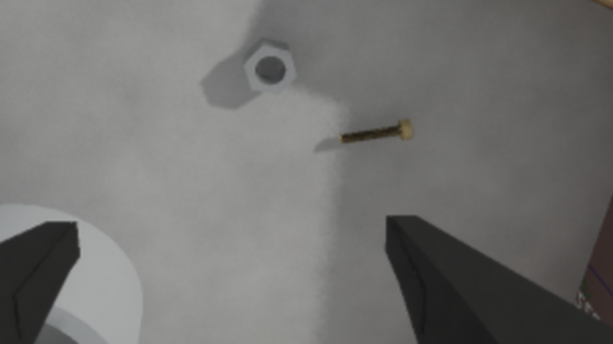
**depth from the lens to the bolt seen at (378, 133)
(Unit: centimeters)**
I'd estimate 23.6 cm.

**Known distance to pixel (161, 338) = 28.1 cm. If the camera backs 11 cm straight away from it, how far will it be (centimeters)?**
It works out to 39.1 cm.

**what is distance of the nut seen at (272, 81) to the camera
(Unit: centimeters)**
22.1 cm.

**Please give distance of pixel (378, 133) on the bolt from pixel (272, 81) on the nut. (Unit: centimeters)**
4.5 cm

